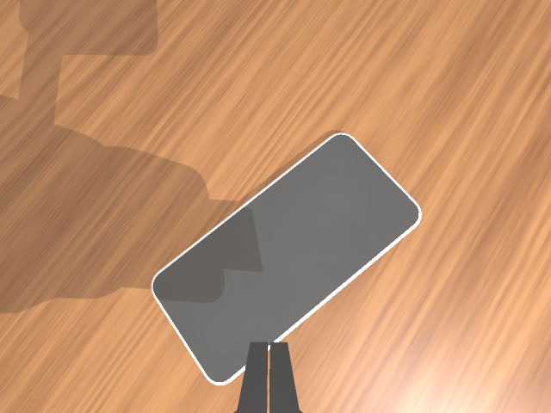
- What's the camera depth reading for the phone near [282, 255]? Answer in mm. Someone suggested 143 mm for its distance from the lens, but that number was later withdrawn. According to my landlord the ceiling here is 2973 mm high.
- 183 mm
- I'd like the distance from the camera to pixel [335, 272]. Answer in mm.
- 178 mm
